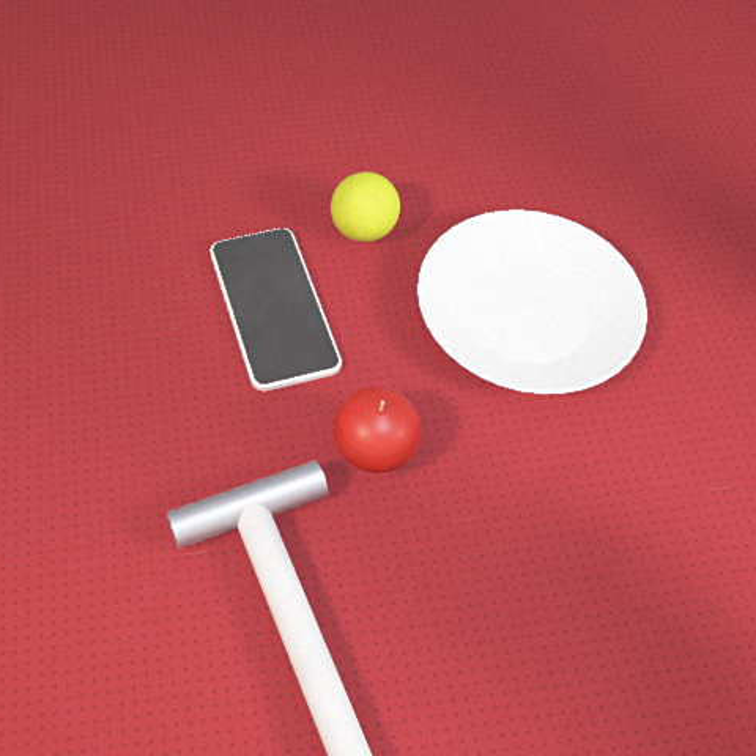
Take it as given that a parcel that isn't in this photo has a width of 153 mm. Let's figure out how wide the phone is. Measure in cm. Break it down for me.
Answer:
Depth ~ 76.1 cm
Edges: (231, 322), (316, 295)
Size in the image = sqrt((316 - 231)**2 + (322 - 295)**2) = 89 px
Focal length ~ 960 px
Real size = depth * size in the image / focal length = 76.1 * 89 / 960 = 7.1 cm
